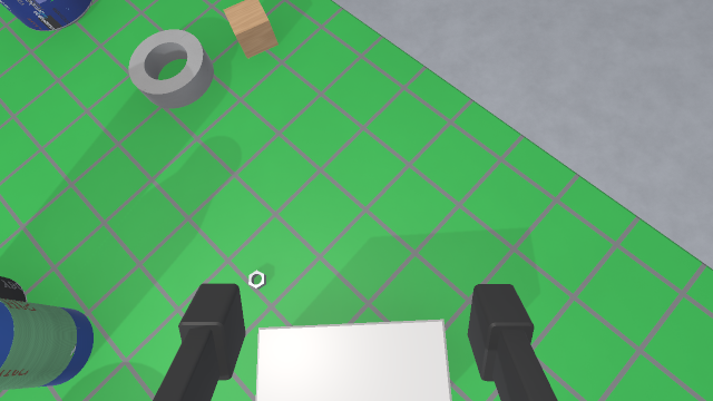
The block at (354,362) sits 20.6 cm from the camera.
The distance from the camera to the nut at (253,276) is 27.4 cm.
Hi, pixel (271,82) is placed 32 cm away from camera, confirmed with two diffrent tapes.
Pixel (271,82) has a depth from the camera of 32 cm.
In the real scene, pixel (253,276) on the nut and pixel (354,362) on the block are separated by 9.6 cm, point to point.
